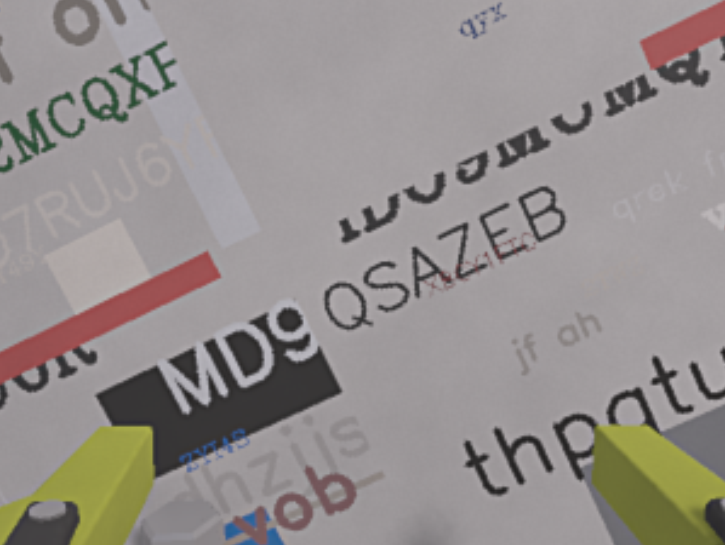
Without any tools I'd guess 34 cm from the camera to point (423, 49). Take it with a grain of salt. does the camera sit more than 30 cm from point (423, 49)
nope
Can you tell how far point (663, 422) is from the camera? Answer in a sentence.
Point (663, 422) sits 19 cm from the camera.
